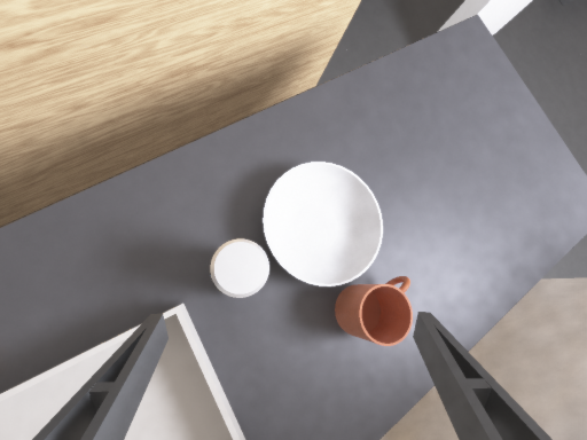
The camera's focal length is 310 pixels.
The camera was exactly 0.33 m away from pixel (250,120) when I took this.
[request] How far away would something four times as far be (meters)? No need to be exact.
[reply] 1.32 m
